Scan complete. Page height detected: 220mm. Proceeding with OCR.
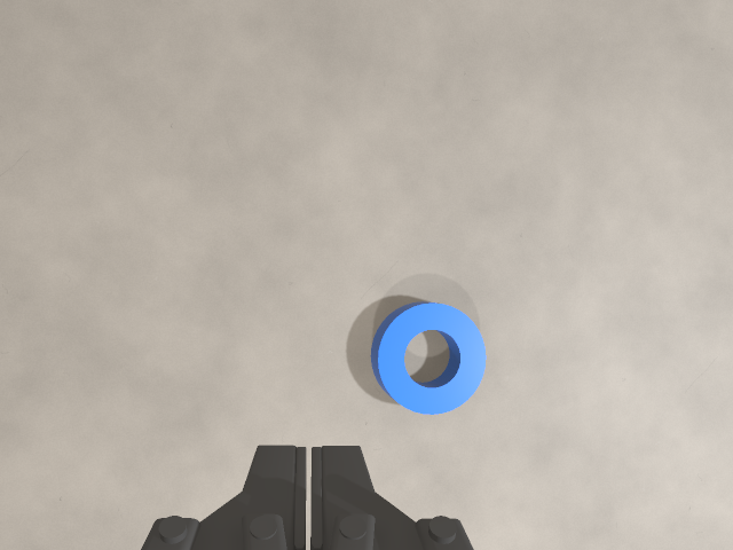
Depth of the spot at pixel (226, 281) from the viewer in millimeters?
Approximately 374mm.

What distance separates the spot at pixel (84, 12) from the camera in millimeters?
Approximately 358mm.

